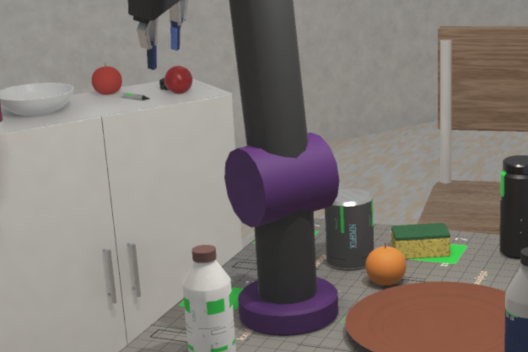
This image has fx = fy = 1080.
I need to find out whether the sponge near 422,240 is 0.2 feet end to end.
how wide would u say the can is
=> 0.2 feet.
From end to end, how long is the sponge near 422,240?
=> 0.3 feet.
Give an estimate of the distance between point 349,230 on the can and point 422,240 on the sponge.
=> 0.4 feet.
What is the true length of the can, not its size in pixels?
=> 0.4 feet.
